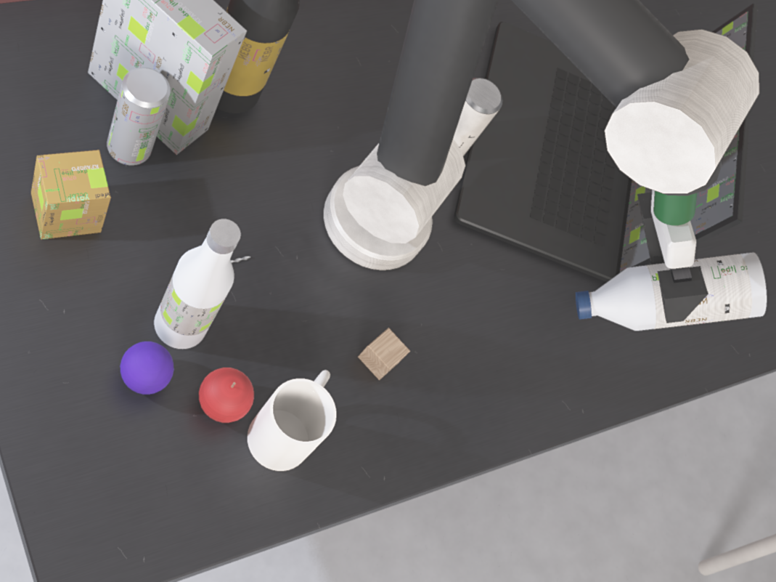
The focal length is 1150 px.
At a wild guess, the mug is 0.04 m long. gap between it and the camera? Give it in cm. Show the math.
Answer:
Physical size ≈ 11.0 cm
Edge pixels: (256, 458), (324, 389)
Size in pixels = √((324 - 256)² + (458 - 389)²) = 97 px
Distance from the camera = focal length × physical size / size in pixels = 1150 × 11.0 / 97 = 130.4 cm
